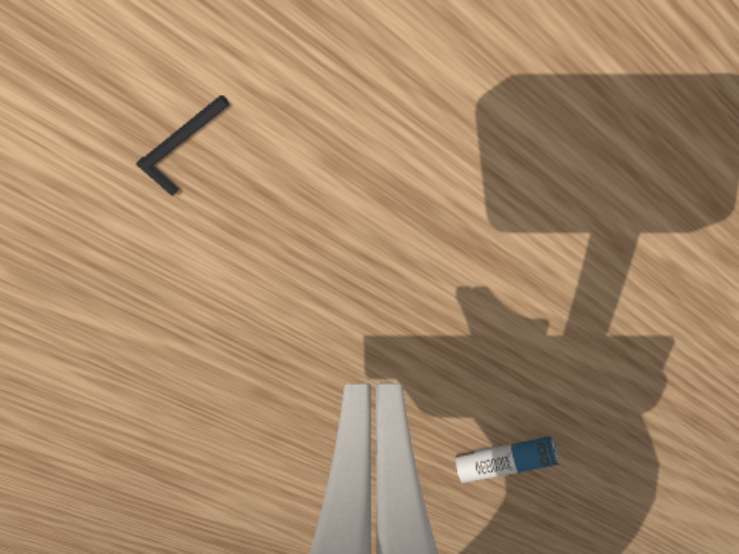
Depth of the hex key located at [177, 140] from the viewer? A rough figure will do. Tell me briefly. Close to 20 cm.
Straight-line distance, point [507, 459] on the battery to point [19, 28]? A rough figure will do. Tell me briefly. Looks like 27 cm.
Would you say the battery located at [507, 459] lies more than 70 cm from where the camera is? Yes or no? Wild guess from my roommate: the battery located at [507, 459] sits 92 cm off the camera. no
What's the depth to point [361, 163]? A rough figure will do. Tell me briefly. Depth: 21 cm.
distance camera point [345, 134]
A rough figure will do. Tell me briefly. Depth: 21 cm.
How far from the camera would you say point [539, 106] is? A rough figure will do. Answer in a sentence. It's about 20 cm away.
